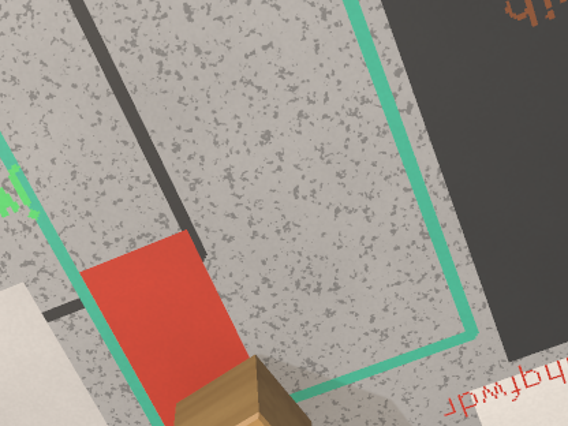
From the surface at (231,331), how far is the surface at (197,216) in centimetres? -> Estimated: 2.5 cm.
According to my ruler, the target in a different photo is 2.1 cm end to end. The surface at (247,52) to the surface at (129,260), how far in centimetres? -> About 4.5 cm, straight-line.
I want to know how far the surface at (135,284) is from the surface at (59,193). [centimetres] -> They're about 2.3 cm apart.
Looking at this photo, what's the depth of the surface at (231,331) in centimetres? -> Roughly 15.6 cm.
